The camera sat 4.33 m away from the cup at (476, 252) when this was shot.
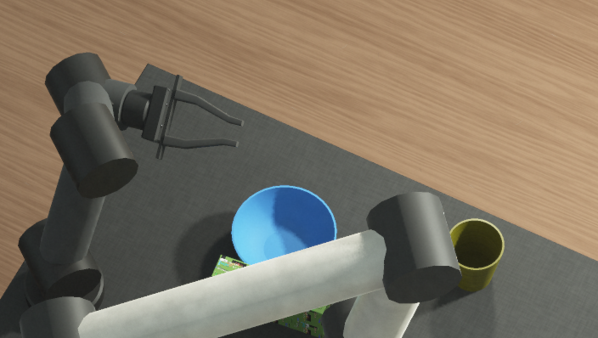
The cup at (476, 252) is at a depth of 4.33 m.
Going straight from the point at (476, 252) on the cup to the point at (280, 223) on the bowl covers 0.32 m.
